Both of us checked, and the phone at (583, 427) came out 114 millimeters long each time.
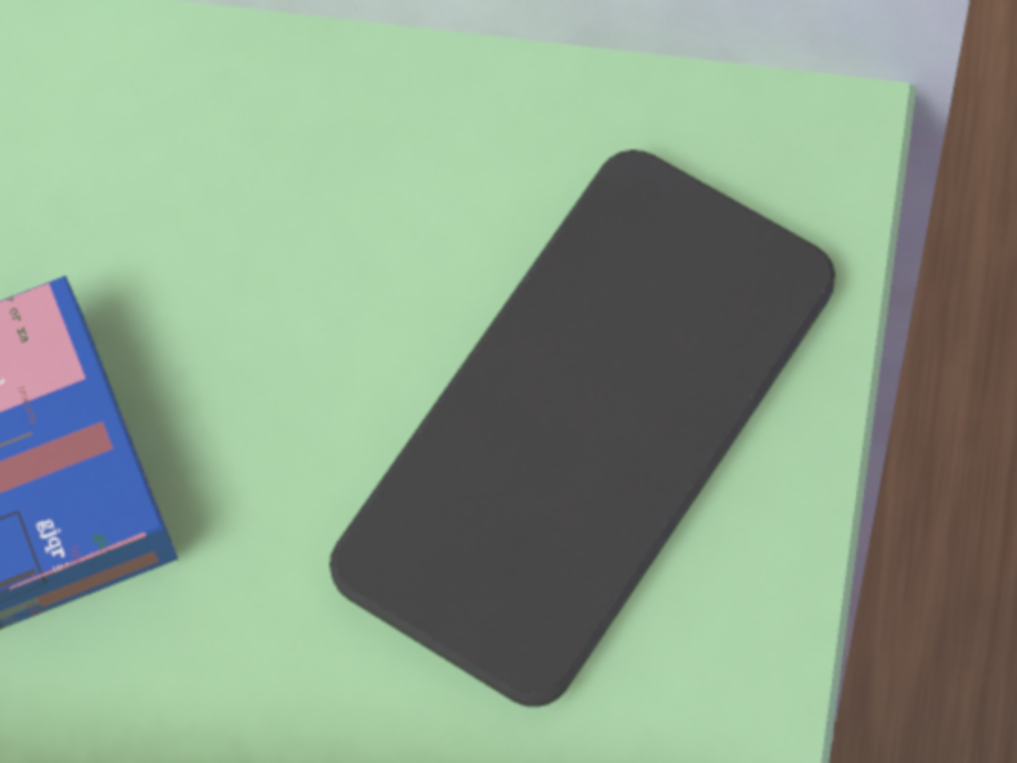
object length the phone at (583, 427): 114 millimeters
